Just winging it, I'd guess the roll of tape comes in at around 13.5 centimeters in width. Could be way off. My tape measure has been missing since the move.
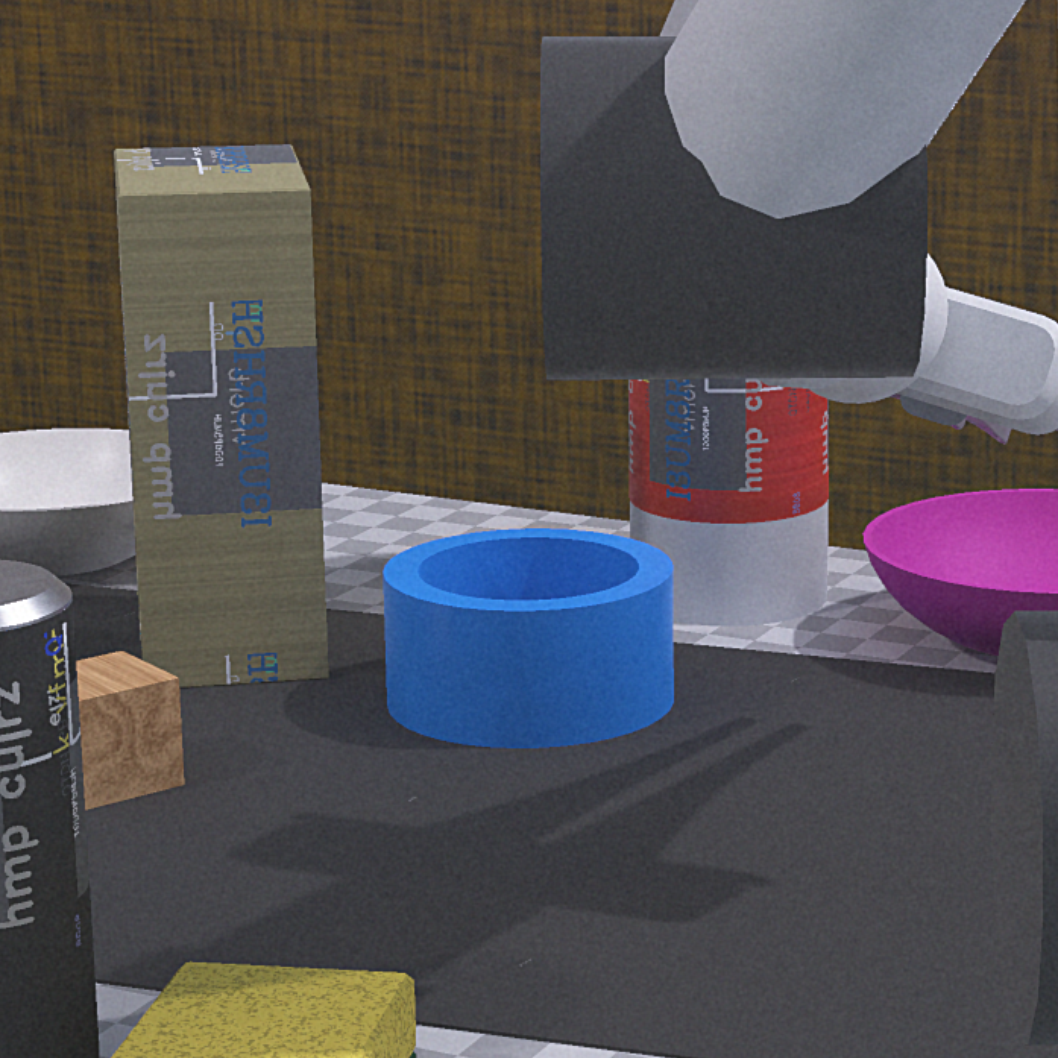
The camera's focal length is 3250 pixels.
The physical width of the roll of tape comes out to 9.7 centimeters.
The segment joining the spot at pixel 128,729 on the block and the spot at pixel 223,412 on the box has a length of 13.6 centimeters.
